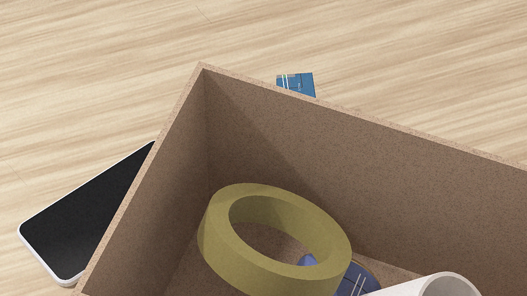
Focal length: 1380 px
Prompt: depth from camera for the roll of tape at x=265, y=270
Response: 89.4 centimeters.

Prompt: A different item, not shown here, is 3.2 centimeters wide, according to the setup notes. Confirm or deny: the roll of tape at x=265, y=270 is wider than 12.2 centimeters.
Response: No.

